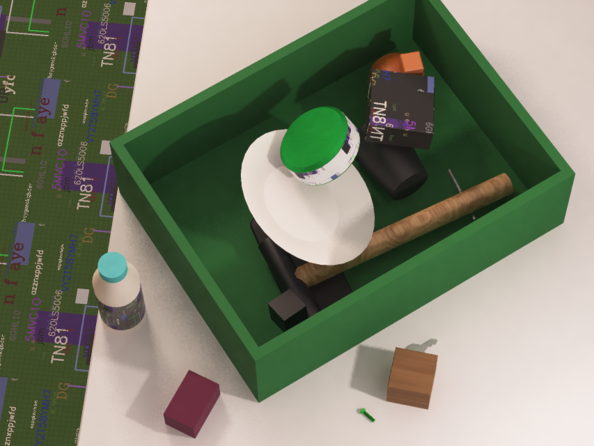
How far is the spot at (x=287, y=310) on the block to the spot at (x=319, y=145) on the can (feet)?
Approximately 0.6 ft.

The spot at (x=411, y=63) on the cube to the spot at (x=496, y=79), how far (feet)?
Approximately 0.3 ft.

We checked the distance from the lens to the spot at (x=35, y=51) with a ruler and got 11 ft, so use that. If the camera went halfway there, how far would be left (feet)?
5.5 ft.

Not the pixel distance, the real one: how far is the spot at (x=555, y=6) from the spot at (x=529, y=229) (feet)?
Approximately 1 ft.

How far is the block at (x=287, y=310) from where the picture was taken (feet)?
Approximately 6.9 ft.

